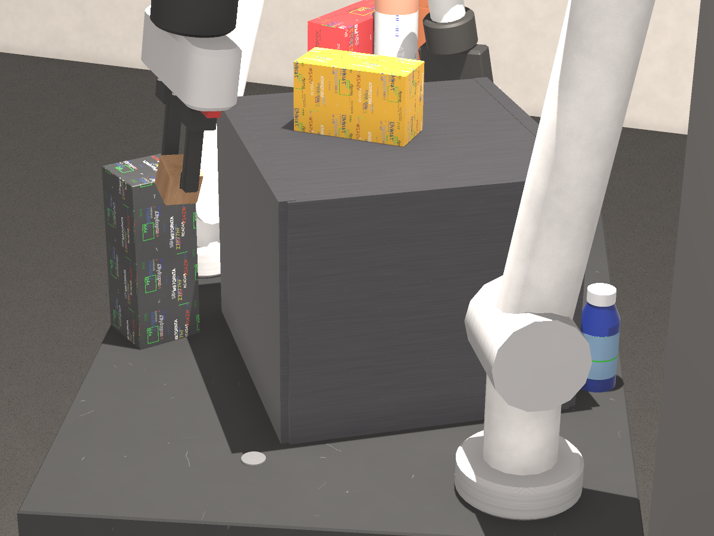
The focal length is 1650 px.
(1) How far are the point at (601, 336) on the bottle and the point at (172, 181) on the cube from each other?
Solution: 0.56 metres.
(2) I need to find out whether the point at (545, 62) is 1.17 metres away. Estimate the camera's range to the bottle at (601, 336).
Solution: 1.71 metres.
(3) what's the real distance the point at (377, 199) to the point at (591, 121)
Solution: 0.25 metres.
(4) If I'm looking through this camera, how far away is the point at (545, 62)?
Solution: 5.16 metres.
